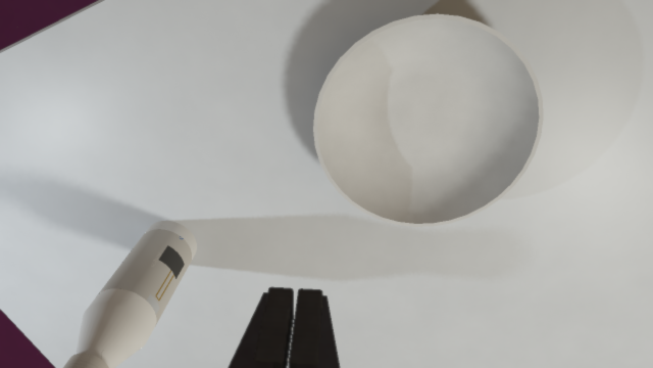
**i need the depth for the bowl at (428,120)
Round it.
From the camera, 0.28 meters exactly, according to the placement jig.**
0.28 meters

